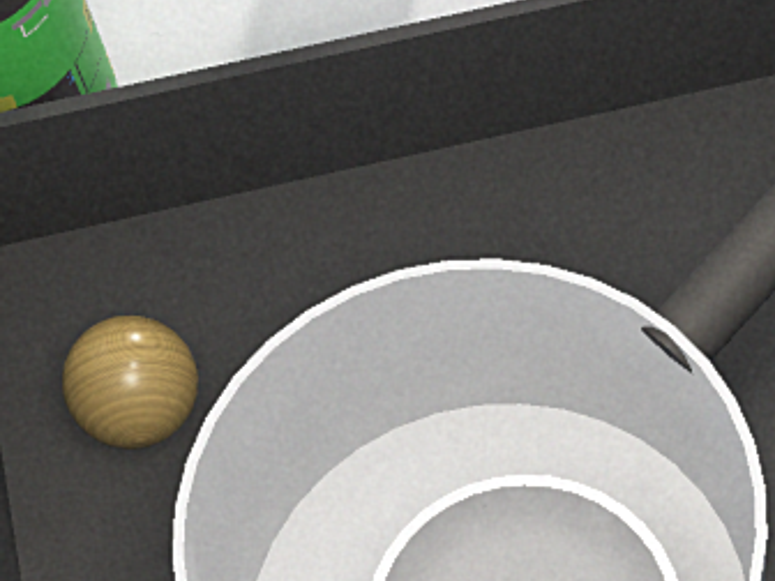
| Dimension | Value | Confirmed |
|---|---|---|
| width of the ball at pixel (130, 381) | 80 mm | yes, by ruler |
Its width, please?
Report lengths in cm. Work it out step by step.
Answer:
True size ≈ 8.0 cm (as stated)
There's nothing to calculate: the width is 8.0 cm.
